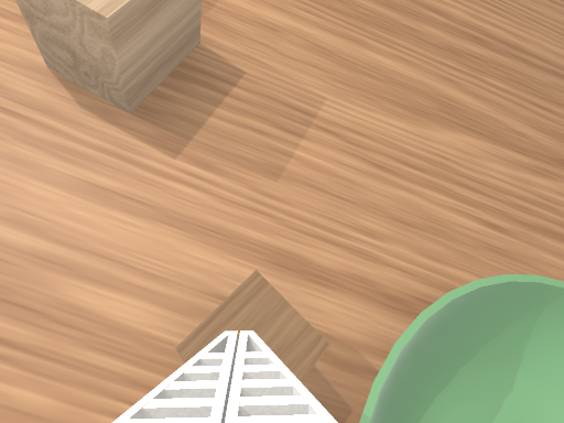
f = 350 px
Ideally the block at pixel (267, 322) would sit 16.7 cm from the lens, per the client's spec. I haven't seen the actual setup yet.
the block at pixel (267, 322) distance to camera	12.1 cm
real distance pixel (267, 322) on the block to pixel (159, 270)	6.2 cm
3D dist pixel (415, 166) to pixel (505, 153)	7.4 cm
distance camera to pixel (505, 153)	23.8 cm
